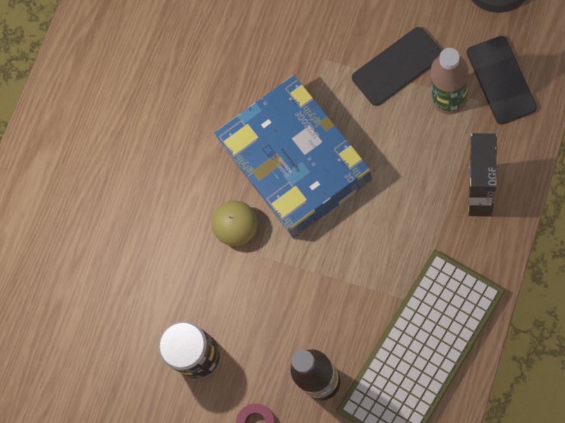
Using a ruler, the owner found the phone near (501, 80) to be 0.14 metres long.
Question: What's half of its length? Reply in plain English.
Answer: Going by the figure you gave, it's 0.07 metres.

